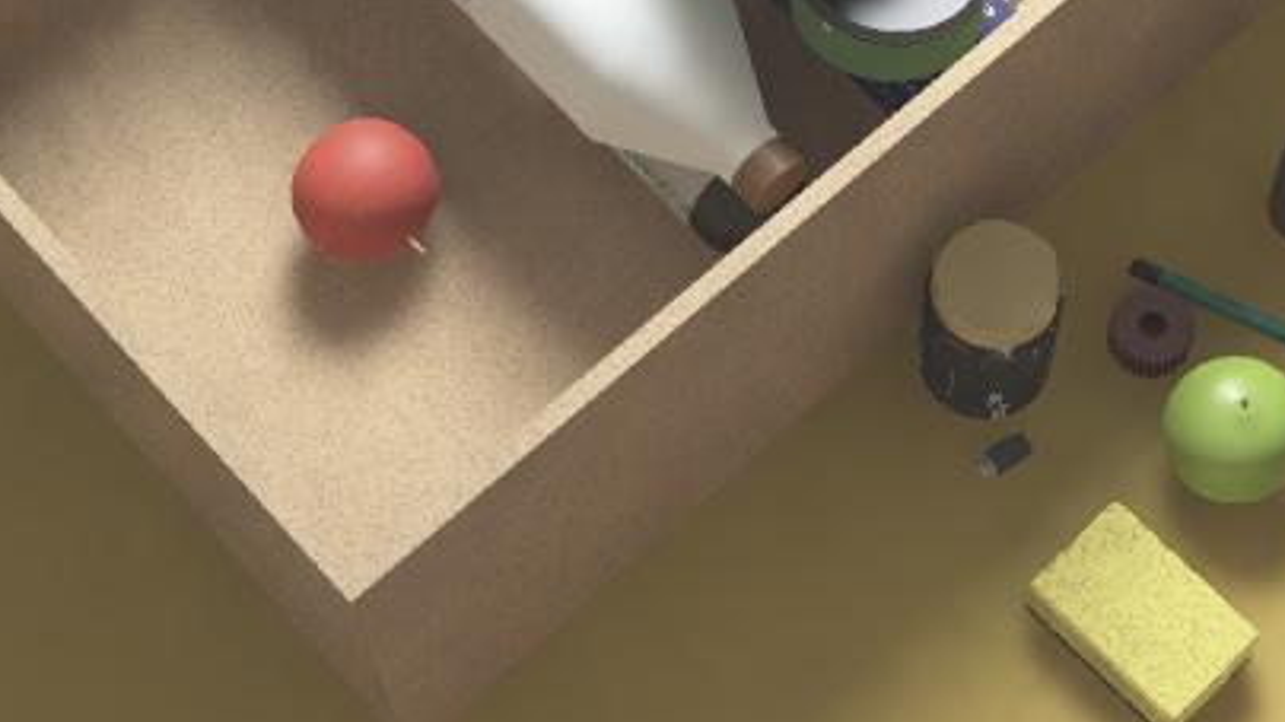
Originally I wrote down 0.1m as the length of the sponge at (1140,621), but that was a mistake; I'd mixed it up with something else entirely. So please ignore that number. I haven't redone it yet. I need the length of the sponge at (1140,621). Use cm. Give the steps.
Depth: about 140.3 cm
Edges: (1068, 547), (1214, 693)
Span in pixels = sqrt((1214 - 1068)^2 + (693 - 547)^2) = 206 px
Focal length: about 3260 px
Actual span = depth * span in pixels / focal length = 140.3 * 206 / 3260 = 8.9 cm
